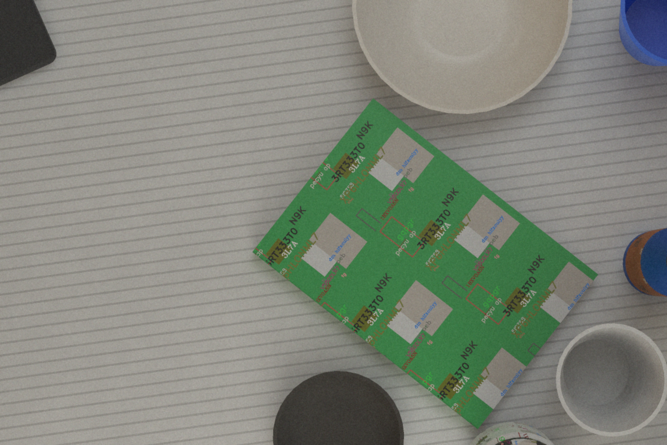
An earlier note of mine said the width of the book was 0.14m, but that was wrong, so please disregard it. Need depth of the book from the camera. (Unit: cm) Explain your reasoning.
True size ≈ 15.0 cm
Opposite edges: (365, 340), (485, 186)
Apparent size = √((485 - 365)² + (340 - 186)²) = 195 px
Focal length ≈ 1610 px
Depth = focal length · true size / apparent size = 1610 · 15.0 / 195 = 123.8 cm
